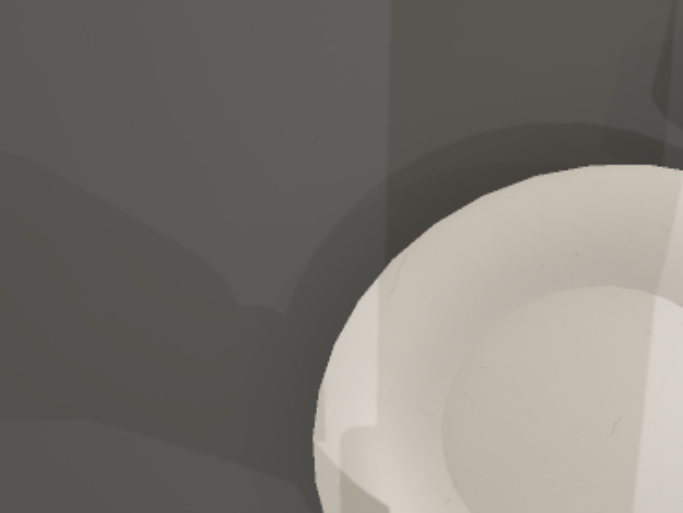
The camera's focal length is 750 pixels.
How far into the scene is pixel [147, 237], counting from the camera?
About 7.5 in from the camera.
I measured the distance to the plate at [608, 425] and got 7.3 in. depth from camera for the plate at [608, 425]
7.3 in, as you mentioned.
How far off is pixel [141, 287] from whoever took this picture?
That's 7.7 in.
